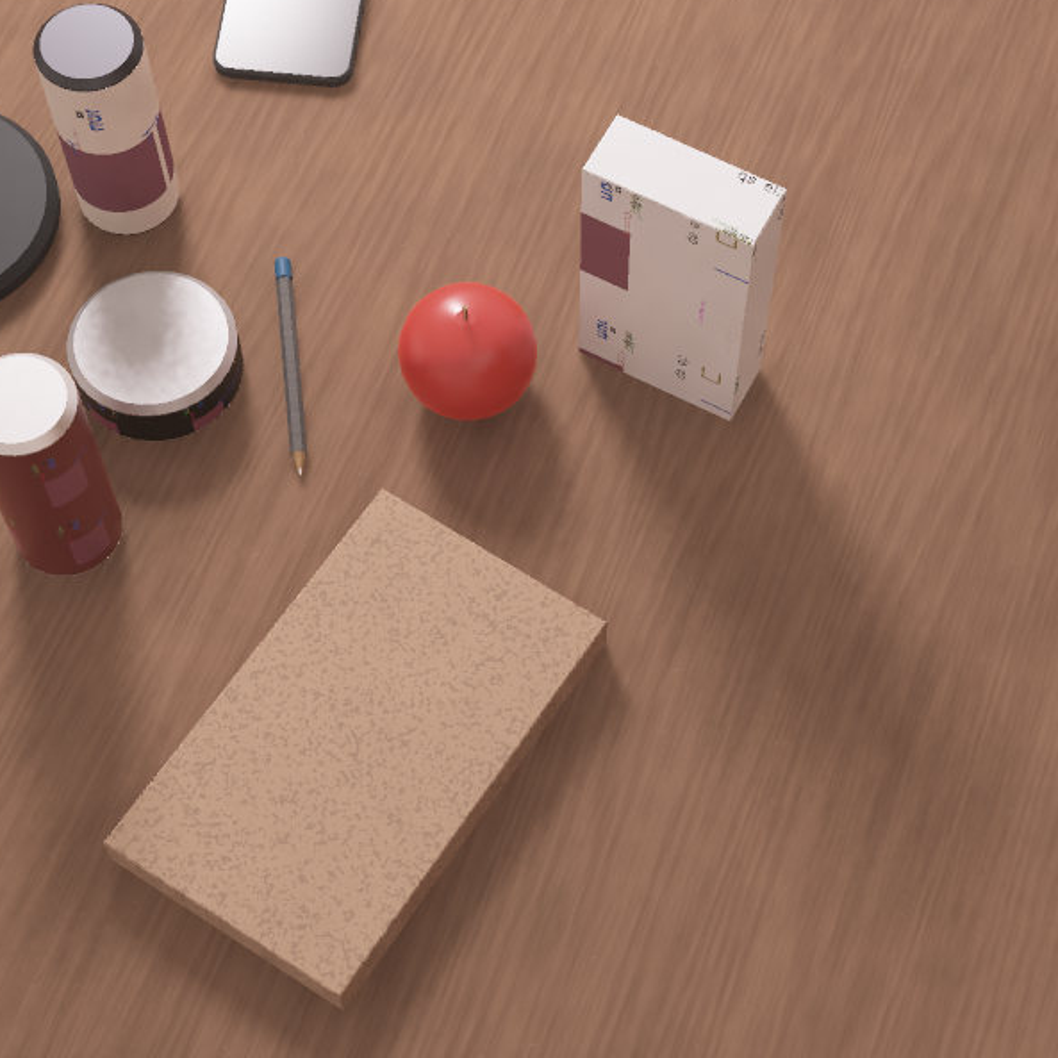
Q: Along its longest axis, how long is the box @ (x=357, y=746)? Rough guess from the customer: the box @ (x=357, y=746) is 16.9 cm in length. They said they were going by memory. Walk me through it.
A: Distance from the camera ≈ 113.0 cm
Opposite edges: (221, 928), (488, 553)
Apparent size = √((488 − 221)² + (928 − 553)²) = 460 px
Focal length ≈ 2400 px
Actual size = distance from the camera × apparent size ÷ focal length = 113.0 × 460 ÷ 2400 = 21.7 cm
